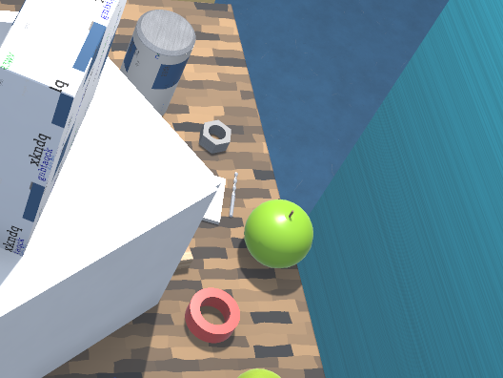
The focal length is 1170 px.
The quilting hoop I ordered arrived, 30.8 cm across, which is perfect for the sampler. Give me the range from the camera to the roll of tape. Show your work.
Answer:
Actual size ≈ 5.2 cm
Opposite edges: (189, 303), (236, 327)
Size in pixels = √((236 - 189)² + (327 - 303)²) = 53 px
Depth = focal length × actual size / size in pixels = 1170 × 5.2 / 53 = 114.8 cm
